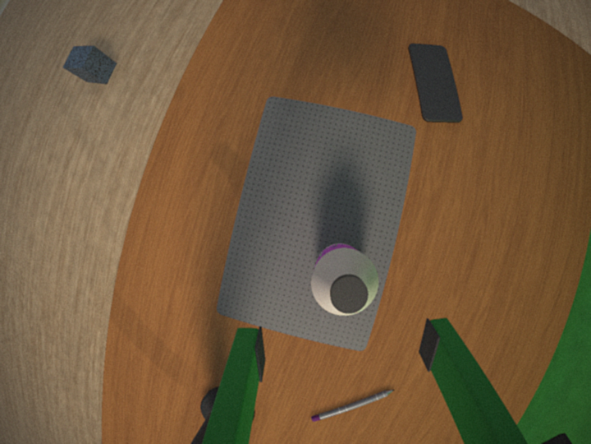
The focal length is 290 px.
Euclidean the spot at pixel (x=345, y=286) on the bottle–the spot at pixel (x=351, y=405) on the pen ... 29 cm
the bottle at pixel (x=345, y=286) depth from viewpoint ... 22 cm
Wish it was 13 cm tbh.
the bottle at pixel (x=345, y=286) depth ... 22 cm
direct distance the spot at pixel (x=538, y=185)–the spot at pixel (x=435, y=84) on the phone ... 24 cm
